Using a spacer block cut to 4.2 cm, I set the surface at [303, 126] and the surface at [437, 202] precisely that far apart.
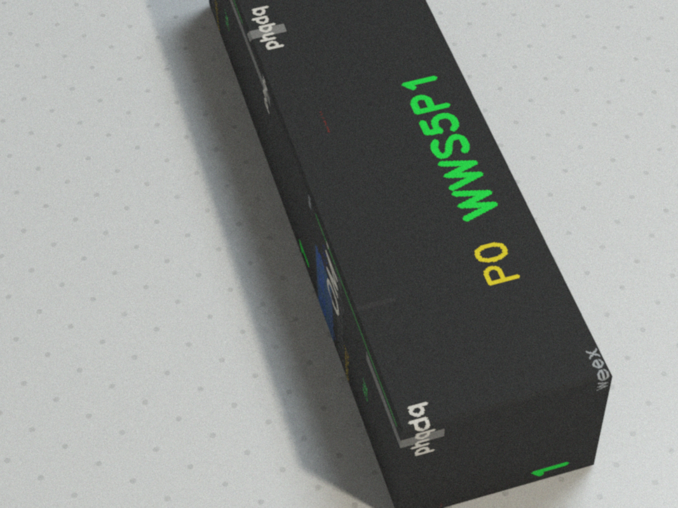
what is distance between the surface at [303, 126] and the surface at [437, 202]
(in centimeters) 4.2 cm.
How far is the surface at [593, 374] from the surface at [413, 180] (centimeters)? Roughly 7 cm.
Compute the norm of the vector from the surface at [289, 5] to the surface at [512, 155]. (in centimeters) Roughly 7.7 cm.
